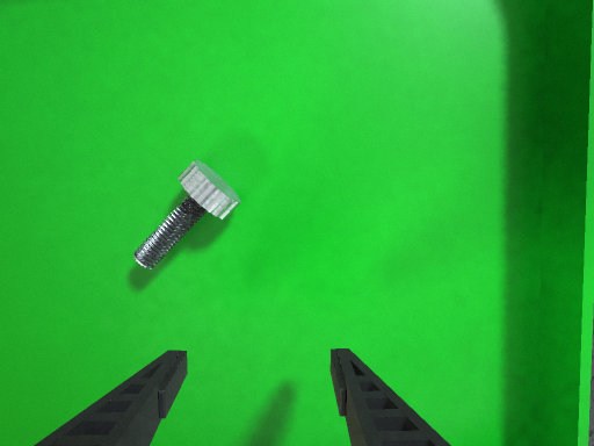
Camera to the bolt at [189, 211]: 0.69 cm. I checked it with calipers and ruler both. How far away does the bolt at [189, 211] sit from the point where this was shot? Roughly 15.4 cm. The 0.69 cm figure must have the wrong number or unit.
